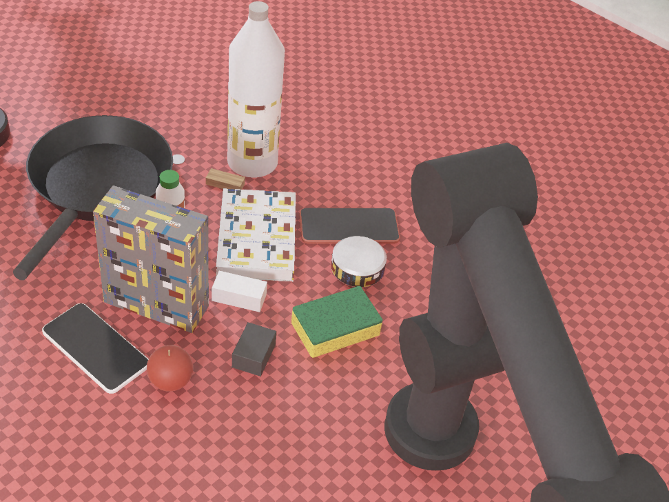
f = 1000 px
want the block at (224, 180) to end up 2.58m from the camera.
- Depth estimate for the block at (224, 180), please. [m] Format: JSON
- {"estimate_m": 1.69}
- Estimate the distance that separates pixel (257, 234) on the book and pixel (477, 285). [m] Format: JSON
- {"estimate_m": 0.59}
